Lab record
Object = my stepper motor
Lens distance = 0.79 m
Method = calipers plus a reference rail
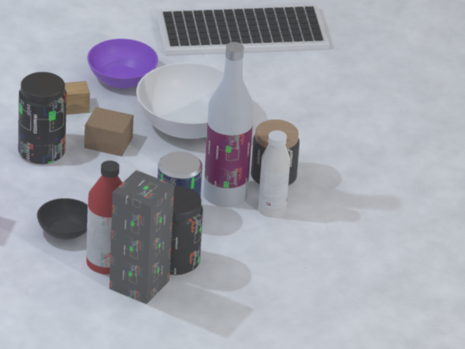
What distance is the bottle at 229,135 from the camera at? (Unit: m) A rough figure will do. It's roughly 4.8 m from the lens.
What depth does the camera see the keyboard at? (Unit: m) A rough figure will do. Maybe 5.3 m.
